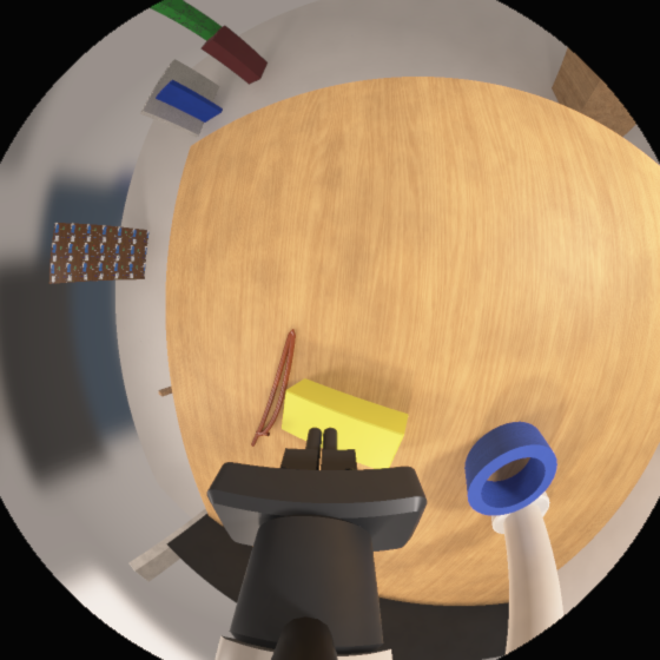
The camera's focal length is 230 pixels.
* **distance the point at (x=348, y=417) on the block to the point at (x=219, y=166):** 43.4 cm
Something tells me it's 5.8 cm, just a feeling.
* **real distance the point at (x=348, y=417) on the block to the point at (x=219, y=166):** 43.4 cm
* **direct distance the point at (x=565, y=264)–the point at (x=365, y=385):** 26.4 cm
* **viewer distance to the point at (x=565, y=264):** 14.1 cm
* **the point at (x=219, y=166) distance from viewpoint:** 29.8 cm
